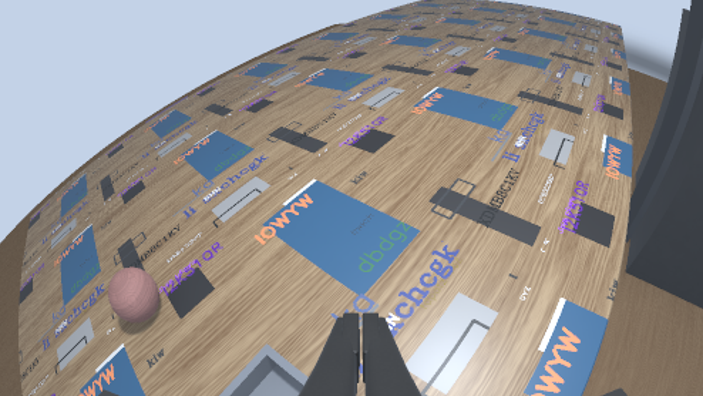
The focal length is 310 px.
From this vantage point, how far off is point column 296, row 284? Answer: 0.274 metres
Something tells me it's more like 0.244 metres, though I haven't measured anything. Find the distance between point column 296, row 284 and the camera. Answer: 0.274 metres
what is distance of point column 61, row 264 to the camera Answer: 0.355 metres
